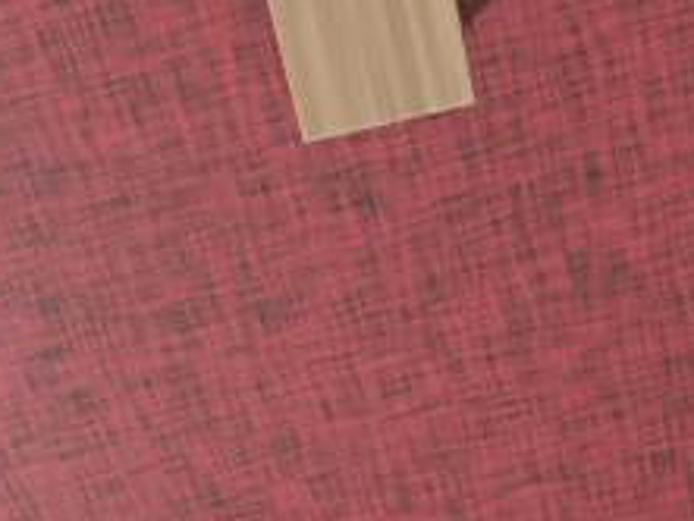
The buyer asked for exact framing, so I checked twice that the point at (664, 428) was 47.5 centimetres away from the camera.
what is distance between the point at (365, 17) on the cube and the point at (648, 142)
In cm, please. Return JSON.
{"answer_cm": 11.1}
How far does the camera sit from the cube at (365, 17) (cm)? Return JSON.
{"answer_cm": 35.8}
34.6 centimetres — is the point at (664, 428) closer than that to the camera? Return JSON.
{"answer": false}
